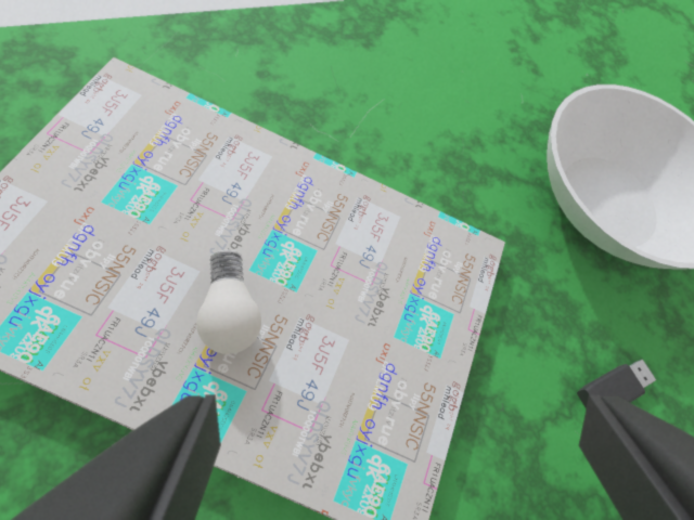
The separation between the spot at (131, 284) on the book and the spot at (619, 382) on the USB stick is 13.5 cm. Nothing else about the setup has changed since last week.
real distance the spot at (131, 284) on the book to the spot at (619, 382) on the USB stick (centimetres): 13.5
